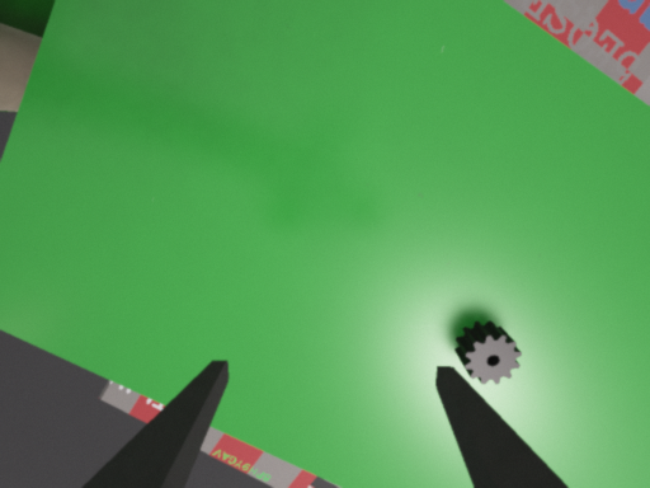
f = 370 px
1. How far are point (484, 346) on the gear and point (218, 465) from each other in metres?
1.079 m
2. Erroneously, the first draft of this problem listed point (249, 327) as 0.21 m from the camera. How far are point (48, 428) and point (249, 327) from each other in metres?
1.148 m
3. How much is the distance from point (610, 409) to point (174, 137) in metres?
0.286 m
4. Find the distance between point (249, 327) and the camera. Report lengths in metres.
0.207 m
